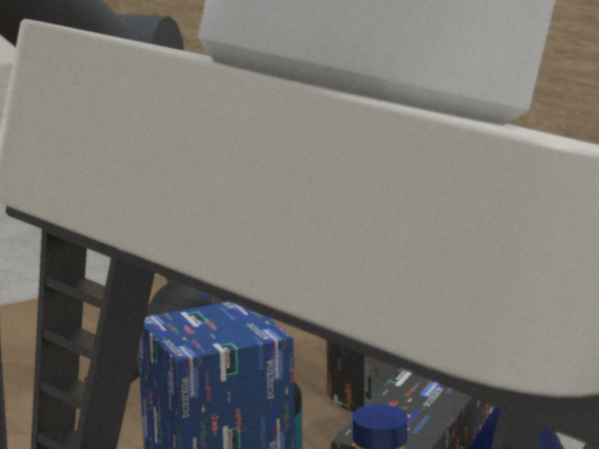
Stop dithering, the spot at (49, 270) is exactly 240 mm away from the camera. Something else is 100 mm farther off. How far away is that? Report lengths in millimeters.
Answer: 340
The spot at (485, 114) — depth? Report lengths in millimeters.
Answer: 189
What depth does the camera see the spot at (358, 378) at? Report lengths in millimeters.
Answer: 1169
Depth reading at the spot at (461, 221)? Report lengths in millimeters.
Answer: 158
